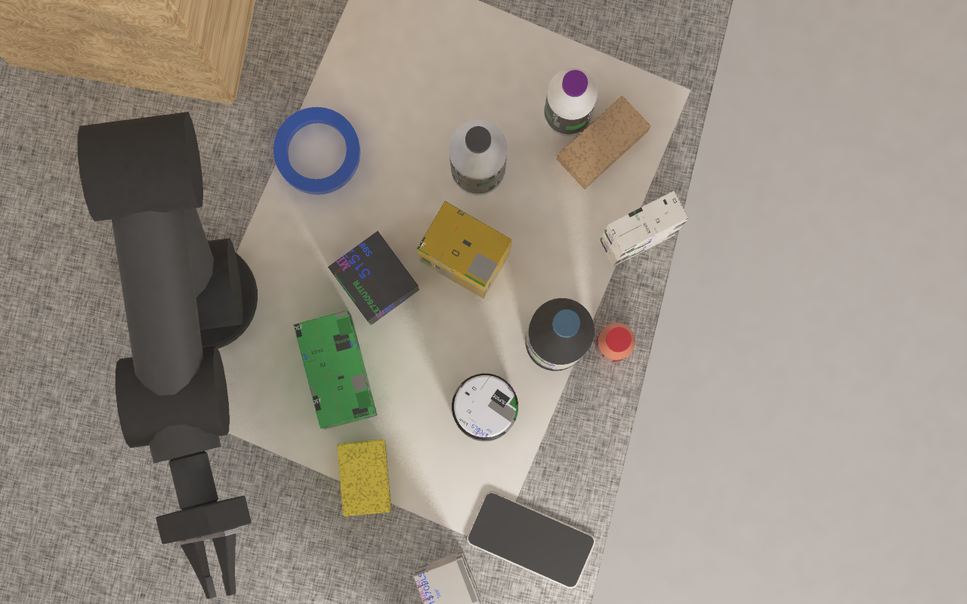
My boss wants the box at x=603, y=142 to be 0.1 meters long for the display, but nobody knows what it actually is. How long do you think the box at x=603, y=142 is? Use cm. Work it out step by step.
Depth ≈ 232.4 cm
Opposite edges: (569, 172), (637, 111)
Size in the image = √((637 − 569)² + (172 − 111)²) = 91 px
Focal length ≈ 1860 px
Physical size = depth × size in the image / focal length = 232.4 × 91 / 1860 = 11.4 cm
